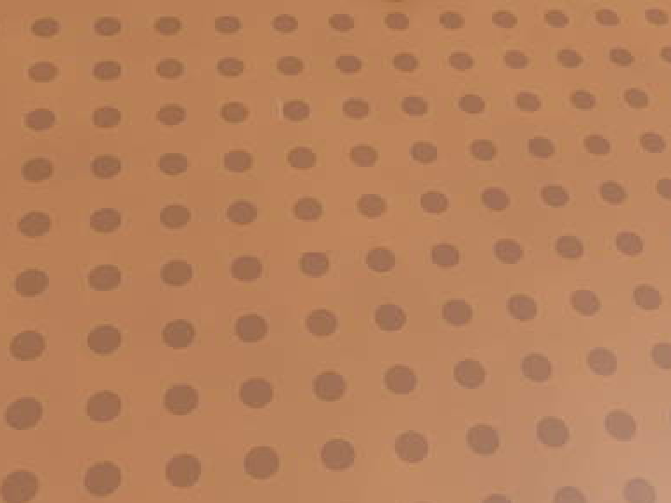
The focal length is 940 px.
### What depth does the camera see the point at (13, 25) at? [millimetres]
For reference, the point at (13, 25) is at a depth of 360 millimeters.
360 millimeters

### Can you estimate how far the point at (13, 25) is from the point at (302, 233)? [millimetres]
139 millimeters

